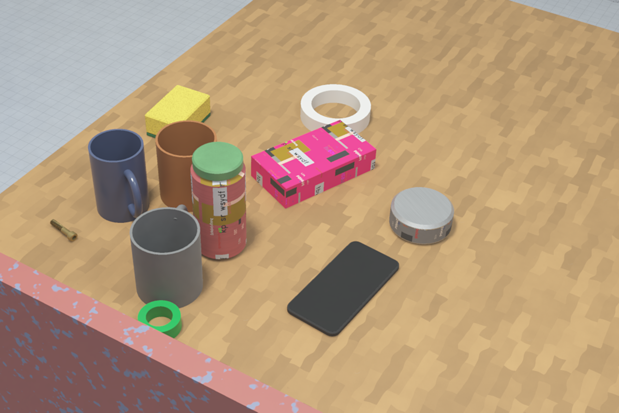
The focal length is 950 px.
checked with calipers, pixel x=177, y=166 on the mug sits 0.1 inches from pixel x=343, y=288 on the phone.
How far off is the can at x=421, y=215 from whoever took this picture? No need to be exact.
~50 inches.
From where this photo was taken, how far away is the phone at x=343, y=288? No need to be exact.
~47 inches.
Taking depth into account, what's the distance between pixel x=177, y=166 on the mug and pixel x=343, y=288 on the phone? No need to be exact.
I think there's been a mix-up: it looks like 11 inches, not 0.1 inches.
